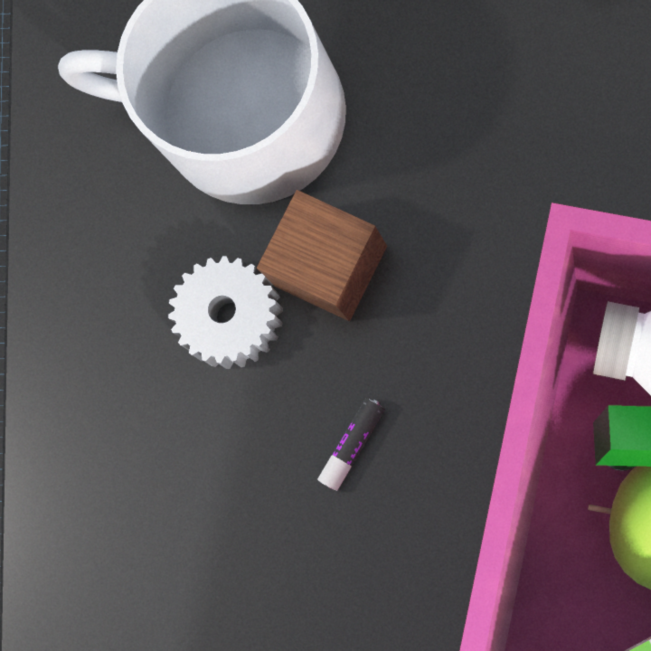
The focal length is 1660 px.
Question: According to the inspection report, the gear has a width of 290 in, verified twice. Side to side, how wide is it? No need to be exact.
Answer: It looks closer to 2 in, so I'd double-check that 290 in.

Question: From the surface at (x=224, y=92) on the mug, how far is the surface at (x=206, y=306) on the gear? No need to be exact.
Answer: approximately 4 in

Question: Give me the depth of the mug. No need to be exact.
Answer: approximately 32 in

